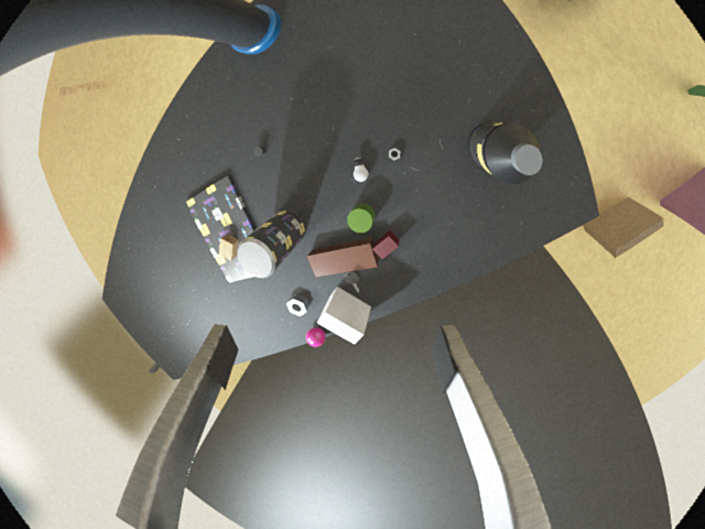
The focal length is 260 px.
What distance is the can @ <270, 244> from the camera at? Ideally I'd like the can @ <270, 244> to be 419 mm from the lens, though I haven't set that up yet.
about 348 mm
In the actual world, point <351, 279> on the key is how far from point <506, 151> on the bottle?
about 340 mm
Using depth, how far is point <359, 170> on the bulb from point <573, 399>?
about 657 mm
